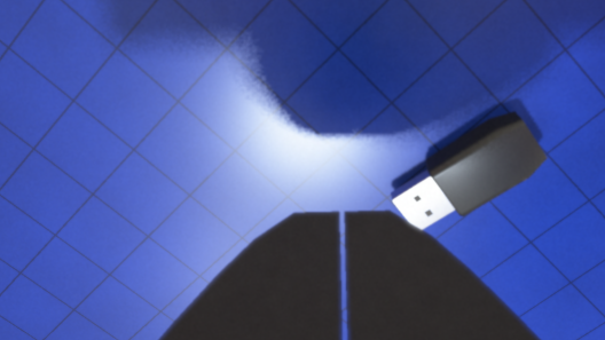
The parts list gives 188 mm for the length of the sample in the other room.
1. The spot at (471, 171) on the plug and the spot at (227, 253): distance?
Approximately 72 mm.
